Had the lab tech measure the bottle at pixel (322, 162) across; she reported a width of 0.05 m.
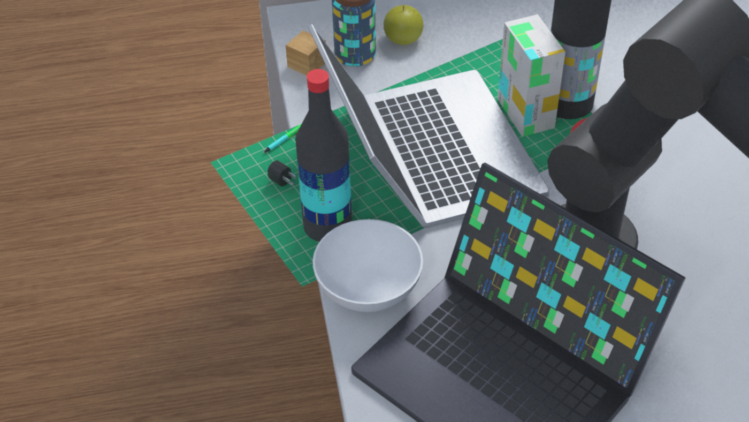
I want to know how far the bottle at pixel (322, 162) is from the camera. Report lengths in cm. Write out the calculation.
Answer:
Real size = 5.0 cm (from the question)
Opposite edges: (296, 157), (348, 152)
Apparent size = √((348 − 296)² + (157 − 152)²) = 52 px
Focal length ≈ 1130 px
Depth = focal length × real size ÷ apparent size = 1130 × 5.0 ÷ 52 = 108.7 cm
